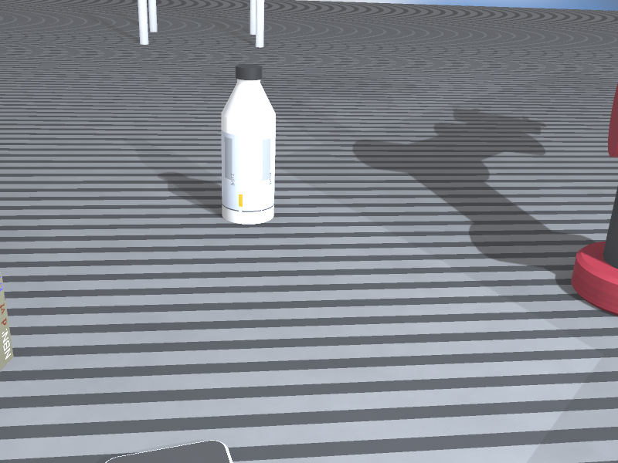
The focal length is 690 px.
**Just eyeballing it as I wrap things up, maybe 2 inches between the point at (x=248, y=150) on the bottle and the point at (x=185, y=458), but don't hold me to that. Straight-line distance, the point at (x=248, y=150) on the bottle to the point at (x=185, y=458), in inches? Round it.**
16 inches

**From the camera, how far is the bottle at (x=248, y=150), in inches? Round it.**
30 inches

